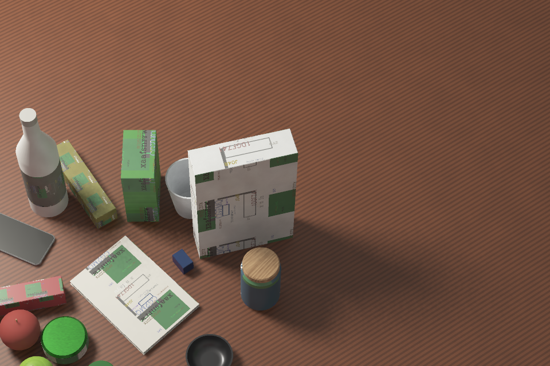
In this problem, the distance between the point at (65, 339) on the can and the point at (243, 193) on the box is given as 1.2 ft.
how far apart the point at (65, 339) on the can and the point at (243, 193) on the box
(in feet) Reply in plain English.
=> A string stretched from the point at (65, 339) on the can to the point at (243, 193) on the box would measure 1.2 ft.
